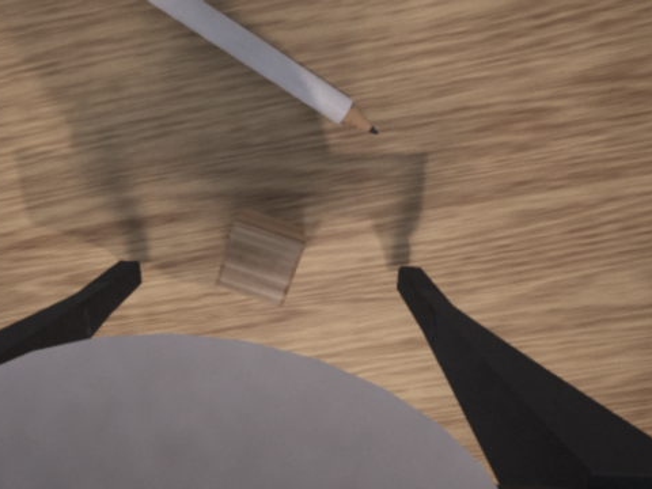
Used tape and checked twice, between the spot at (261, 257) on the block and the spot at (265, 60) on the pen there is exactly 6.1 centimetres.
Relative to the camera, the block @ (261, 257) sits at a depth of 11.6 centimetres.
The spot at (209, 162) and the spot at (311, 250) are 5 centimetres apart.
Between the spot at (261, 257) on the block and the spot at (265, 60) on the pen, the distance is 6.1 centimetres.
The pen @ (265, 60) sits 11.3 centimetres from the camera.
